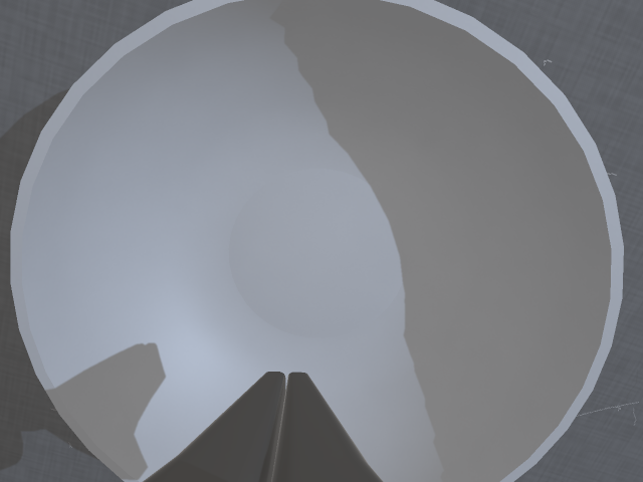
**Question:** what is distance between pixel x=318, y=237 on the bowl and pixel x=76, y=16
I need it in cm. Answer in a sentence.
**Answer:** It's about 10.4 centimetres.

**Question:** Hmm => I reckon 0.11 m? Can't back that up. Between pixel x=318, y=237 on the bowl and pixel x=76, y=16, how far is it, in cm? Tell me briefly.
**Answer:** Around 10.4 centimetres, point to point.

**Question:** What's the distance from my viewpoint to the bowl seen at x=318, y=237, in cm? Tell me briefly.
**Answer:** About 16.4 centimetres.

